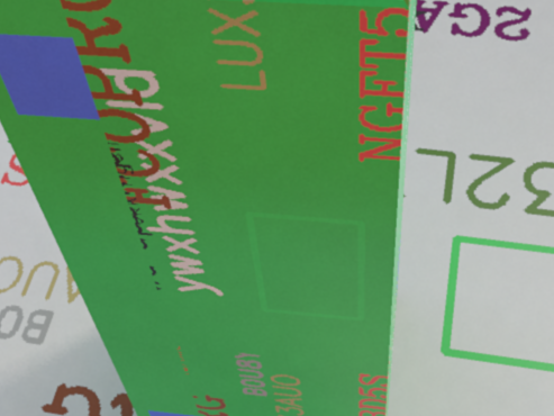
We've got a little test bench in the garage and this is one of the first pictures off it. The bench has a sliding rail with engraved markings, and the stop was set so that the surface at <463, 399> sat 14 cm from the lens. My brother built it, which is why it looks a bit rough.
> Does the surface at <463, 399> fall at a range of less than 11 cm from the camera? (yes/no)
No.
